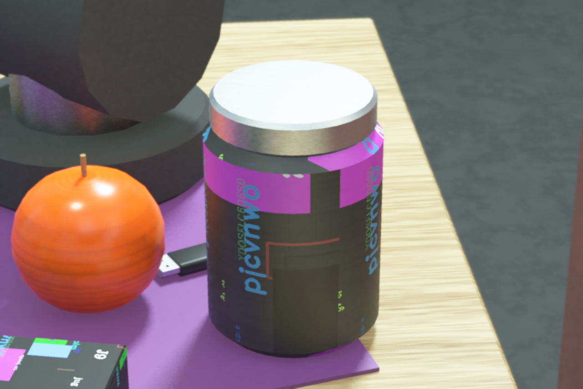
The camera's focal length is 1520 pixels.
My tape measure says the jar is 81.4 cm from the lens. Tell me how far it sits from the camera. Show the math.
Depth = 81.4 cm (your figure)
There's nothing to calculate: the depth is 81.4 cm.
